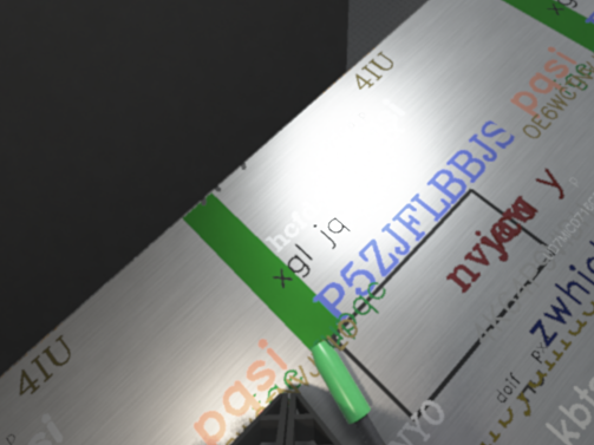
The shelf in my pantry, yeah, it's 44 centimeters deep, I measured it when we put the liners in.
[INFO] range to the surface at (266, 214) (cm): 18
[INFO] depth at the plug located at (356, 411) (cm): 13
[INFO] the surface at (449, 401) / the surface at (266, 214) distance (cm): 12
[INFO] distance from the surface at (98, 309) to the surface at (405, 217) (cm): 16
